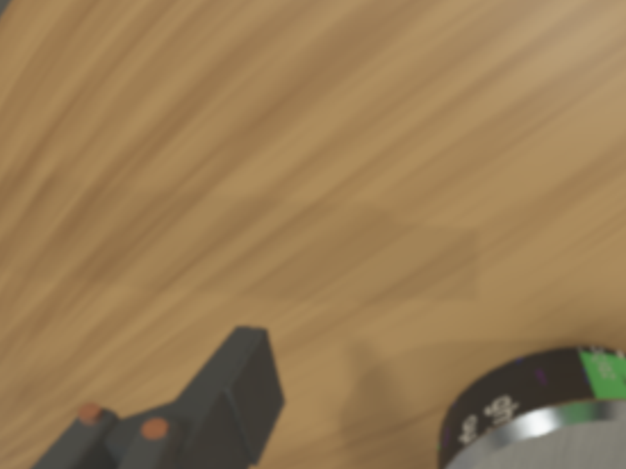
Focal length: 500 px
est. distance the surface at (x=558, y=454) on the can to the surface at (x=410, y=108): 10.4 centimeters
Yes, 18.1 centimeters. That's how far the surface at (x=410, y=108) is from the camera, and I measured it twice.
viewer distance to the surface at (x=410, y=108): 18.1 centimeters
